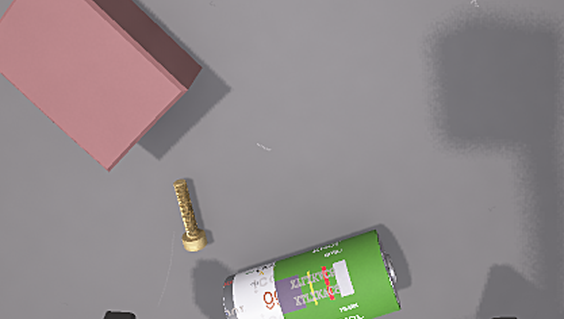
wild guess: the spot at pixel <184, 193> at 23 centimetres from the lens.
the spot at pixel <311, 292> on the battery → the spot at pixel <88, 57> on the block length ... 9 centimetres.
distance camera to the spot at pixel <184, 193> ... 15 centimetres.
